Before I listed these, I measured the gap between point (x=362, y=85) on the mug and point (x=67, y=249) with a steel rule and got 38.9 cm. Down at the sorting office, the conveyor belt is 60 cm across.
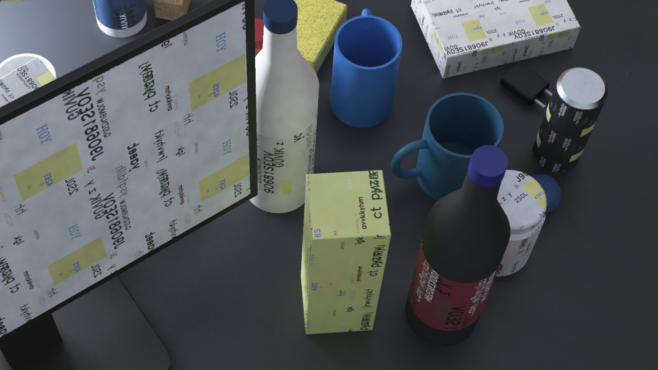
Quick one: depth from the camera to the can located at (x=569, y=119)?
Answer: 119.3 cm
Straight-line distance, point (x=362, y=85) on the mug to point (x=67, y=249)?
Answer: 38.9 cm
